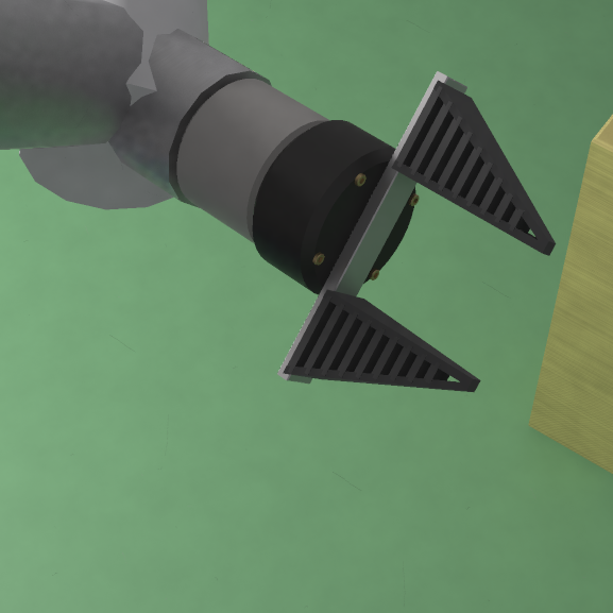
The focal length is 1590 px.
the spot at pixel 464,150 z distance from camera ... 58.7 cm
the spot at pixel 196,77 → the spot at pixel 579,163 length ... 151 cm
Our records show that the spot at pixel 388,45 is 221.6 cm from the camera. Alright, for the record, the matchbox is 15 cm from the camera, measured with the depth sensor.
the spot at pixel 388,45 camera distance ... 221.6 cm
